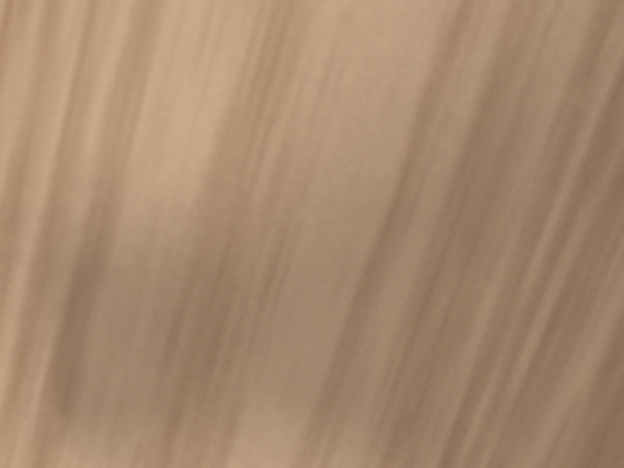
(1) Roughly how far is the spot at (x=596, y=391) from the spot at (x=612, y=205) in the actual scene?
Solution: about 0.031 meters
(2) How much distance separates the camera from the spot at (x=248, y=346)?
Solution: about 0.174 meters
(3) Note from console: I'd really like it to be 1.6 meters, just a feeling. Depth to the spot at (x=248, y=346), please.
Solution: about 0.174 meters
